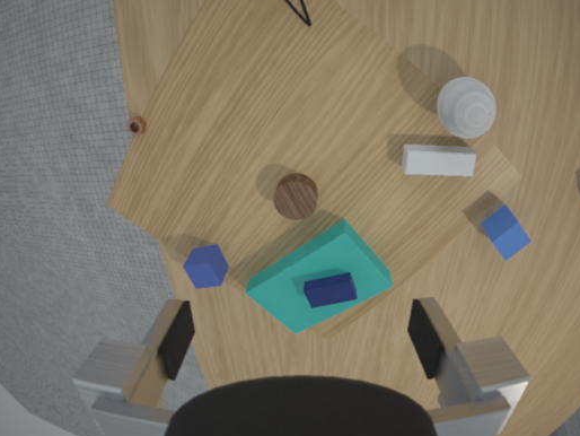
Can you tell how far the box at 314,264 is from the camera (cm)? Roughly 39 centimeters
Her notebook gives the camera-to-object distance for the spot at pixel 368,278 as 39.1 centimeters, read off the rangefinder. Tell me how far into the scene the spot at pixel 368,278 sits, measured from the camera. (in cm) 39.1 centimeters
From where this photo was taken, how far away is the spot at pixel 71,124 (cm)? Roughly 110.3 centimeters
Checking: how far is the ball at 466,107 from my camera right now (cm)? Roughly 25.1 centimeters
